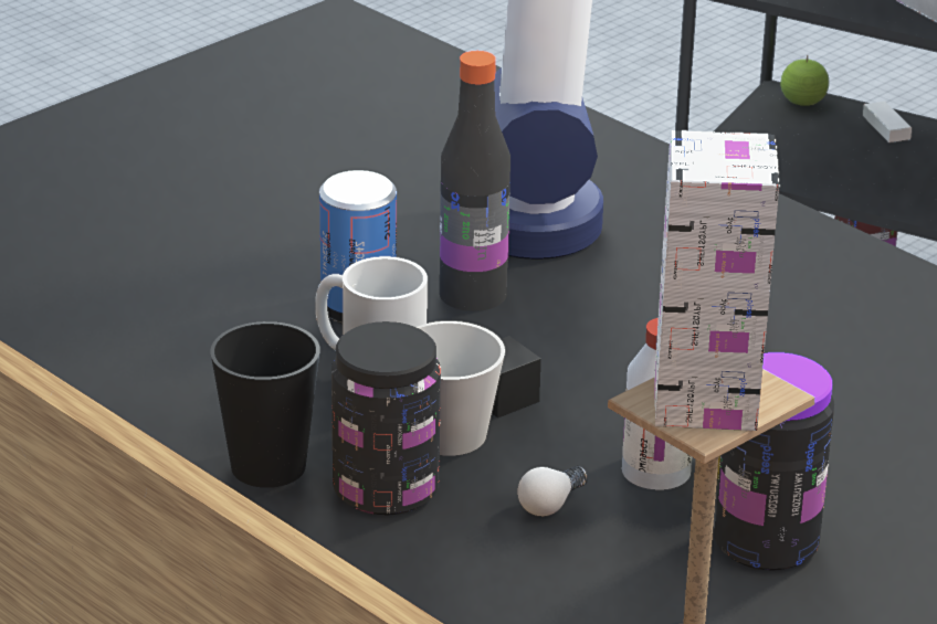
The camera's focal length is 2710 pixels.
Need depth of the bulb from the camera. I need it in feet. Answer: ~6.9 ft.
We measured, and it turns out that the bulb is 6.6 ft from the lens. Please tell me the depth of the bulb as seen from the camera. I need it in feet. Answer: 6.6 ft.
